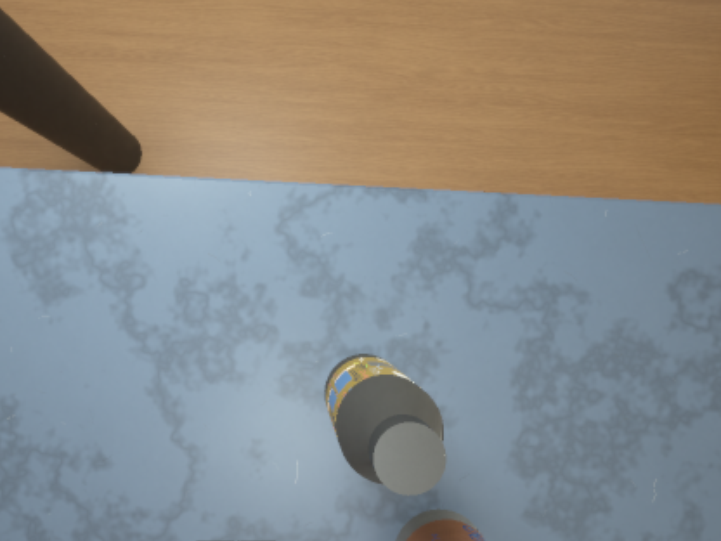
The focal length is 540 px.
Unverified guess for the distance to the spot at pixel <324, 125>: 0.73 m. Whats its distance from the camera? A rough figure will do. about 1.02 m
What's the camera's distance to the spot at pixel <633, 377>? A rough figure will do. about 0.38 m
